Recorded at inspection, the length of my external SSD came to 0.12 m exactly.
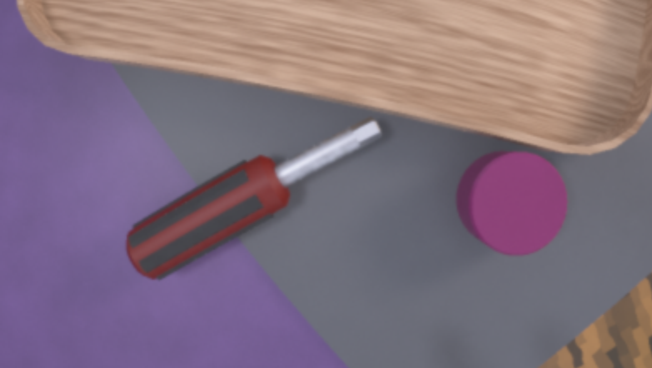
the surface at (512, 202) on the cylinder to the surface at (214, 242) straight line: 0.124 m
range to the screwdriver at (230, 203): 0.206 m
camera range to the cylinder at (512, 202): 0.202 m
